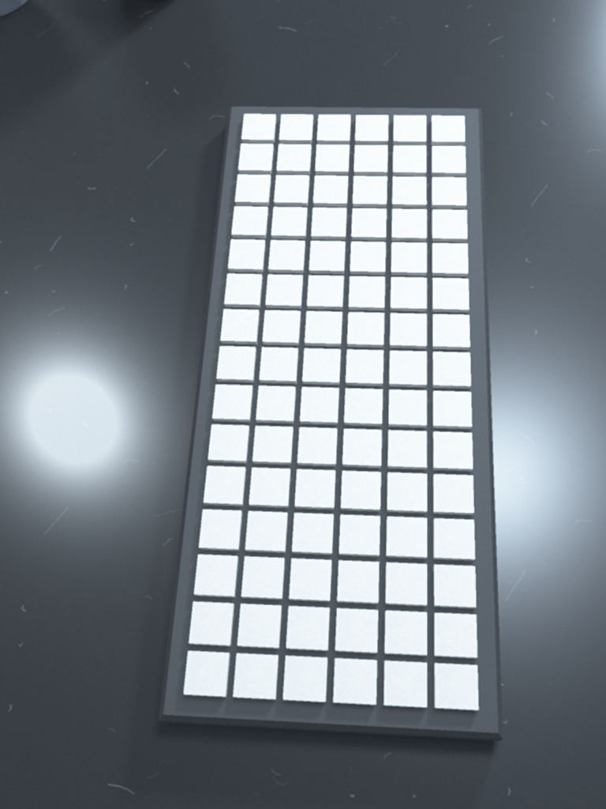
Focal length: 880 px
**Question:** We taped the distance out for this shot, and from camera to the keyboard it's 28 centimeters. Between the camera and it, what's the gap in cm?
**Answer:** 28 centimeters

